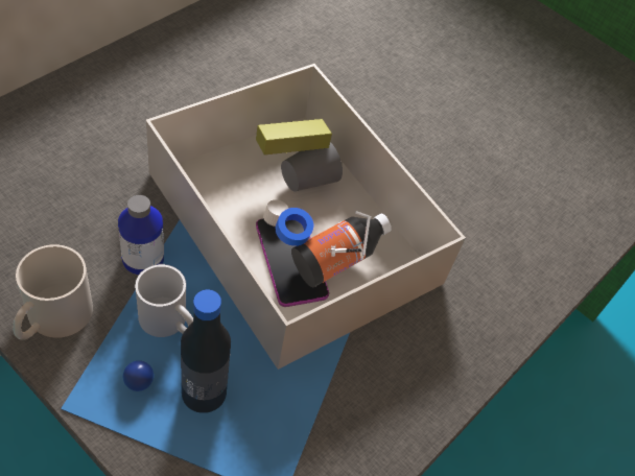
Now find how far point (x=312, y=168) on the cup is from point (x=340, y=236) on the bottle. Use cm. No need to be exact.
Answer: 15cm
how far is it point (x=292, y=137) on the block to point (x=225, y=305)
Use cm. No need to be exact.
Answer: 28cm
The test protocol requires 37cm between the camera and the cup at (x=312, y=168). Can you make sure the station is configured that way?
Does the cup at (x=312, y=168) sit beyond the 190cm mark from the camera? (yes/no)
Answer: no
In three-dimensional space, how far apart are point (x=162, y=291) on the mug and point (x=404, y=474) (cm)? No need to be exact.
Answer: 42cm
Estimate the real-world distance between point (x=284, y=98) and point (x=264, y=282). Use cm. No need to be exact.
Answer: 33cm
